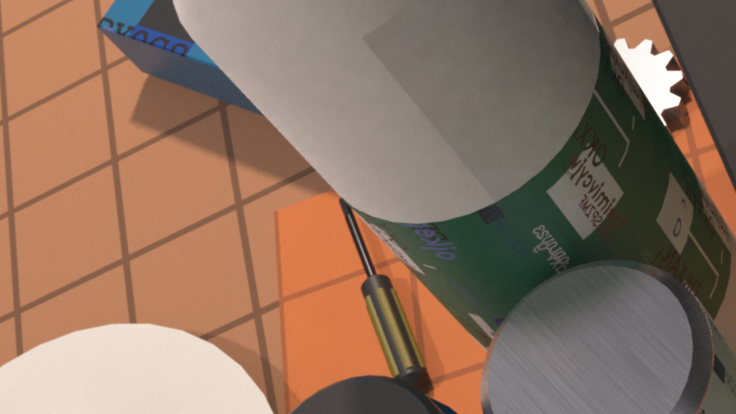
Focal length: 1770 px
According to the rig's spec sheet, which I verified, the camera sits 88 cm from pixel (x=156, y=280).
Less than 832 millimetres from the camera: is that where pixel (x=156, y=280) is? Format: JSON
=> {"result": false}
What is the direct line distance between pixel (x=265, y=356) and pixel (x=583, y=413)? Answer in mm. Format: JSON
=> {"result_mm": 293}
